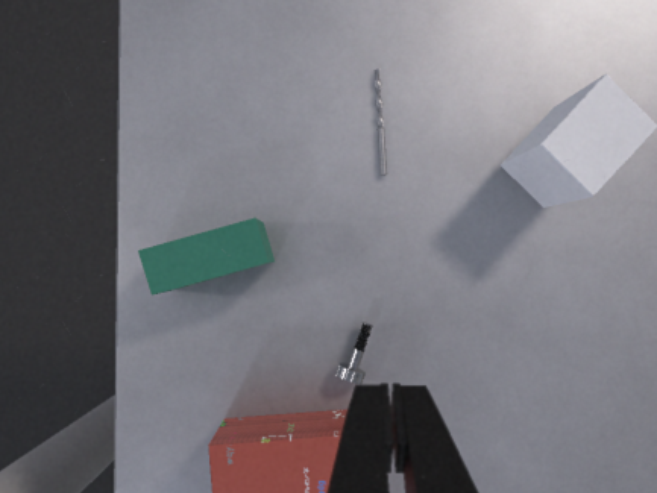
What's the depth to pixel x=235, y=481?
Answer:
11.1in
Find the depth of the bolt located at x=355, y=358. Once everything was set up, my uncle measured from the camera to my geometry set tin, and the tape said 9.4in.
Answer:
12.7in
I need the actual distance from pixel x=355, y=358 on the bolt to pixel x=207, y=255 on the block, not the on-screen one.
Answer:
4.6in
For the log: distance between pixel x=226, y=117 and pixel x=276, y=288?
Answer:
4.6in
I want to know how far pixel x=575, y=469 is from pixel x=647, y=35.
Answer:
11.9in
